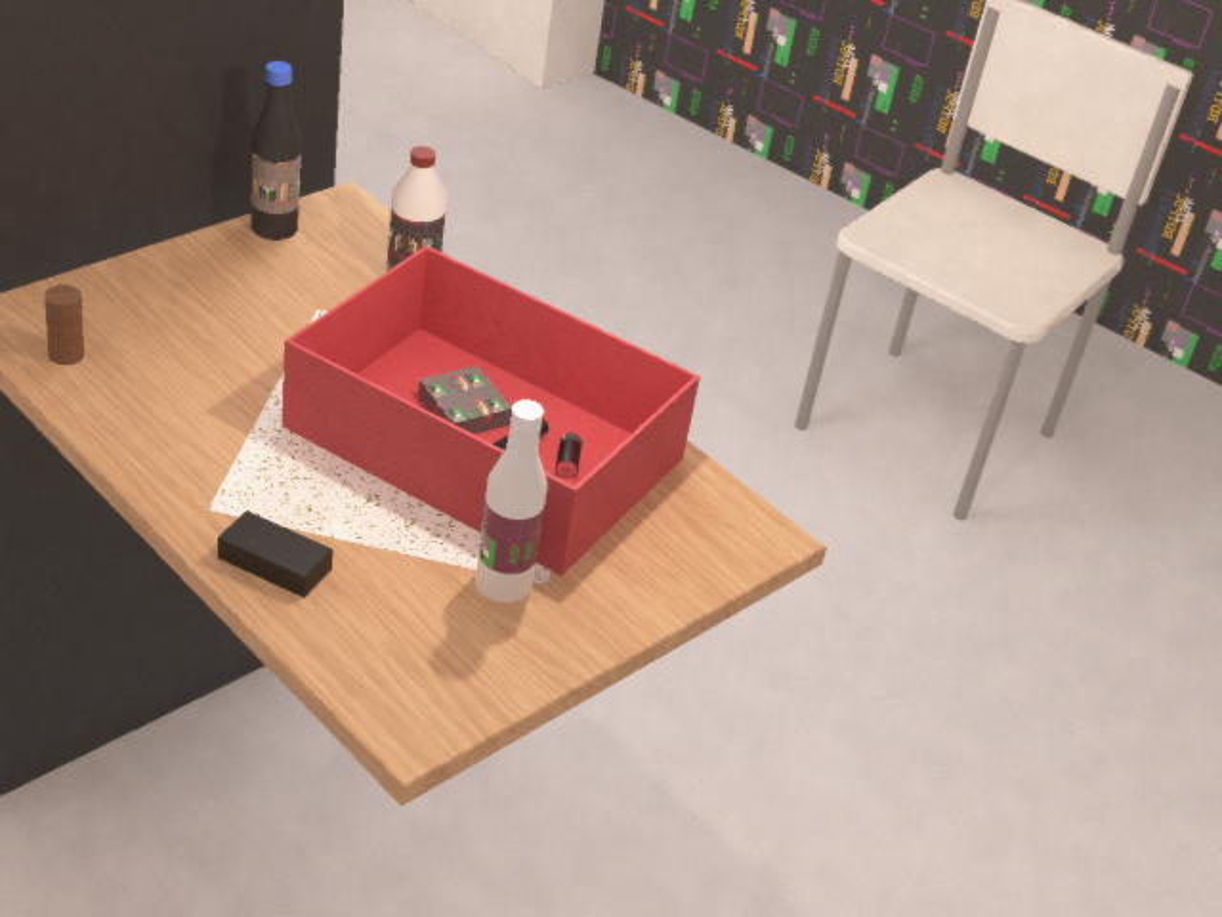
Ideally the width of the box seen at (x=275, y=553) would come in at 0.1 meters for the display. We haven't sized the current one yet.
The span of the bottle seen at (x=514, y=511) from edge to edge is 0.06 meters.
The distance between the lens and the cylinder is 2.08 meters.
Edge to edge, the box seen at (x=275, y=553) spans 0.06 meters.
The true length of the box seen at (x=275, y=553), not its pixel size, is 0.11 meters.
